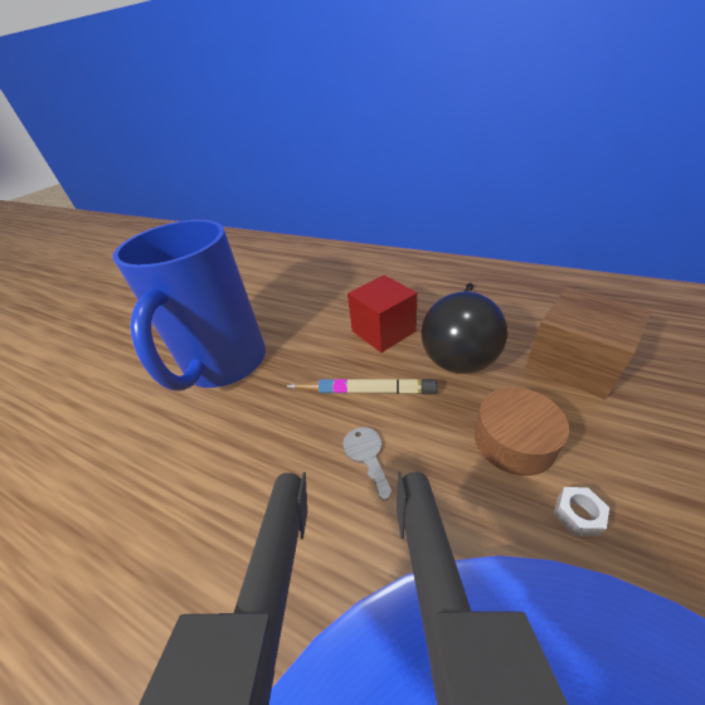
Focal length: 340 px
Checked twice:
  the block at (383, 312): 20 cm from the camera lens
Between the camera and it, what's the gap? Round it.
20 cm
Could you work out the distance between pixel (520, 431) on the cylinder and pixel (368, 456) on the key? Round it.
~7 cm
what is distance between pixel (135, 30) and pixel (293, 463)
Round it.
~75 cm
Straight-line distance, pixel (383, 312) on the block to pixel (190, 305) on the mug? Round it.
~10 cm
